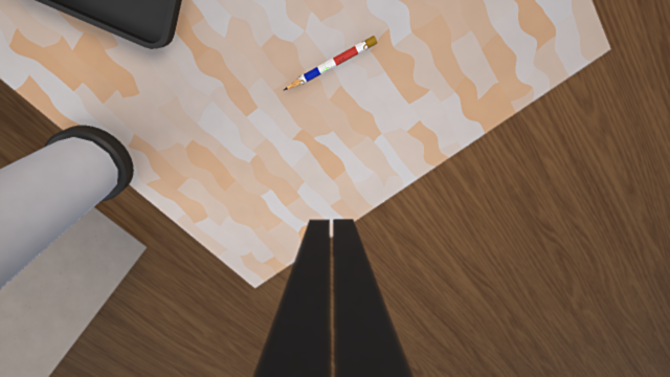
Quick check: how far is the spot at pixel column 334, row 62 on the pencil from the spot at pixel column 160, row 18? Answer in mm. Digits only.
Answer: 176
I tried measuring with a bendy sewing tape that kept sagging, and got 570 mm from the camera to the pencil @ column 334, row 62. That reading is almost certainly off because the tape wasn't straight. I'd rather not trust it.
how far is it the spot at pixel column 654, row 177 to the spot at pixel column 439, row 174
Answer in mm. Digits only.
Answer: 915
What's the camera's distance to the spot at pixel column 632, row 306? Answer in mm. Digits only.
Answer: 1803
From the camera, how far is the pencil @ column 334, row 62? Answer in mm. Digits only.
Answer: 360
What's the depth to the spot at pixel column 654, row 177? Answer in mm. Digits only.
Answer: 1460
